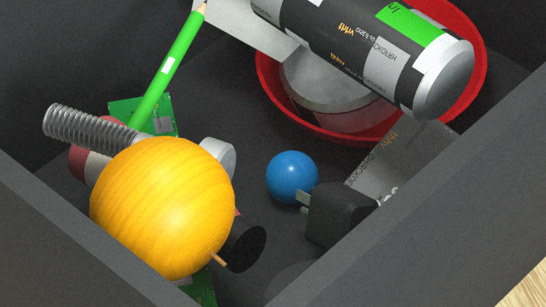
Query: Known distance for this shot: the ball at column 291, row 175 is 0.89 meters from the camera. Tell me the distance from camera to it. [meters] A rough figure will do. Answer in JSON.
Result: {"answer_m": 0.89}
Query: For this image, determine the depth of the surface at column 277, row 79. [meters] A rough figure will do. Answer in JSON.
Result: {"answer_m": 0.96}
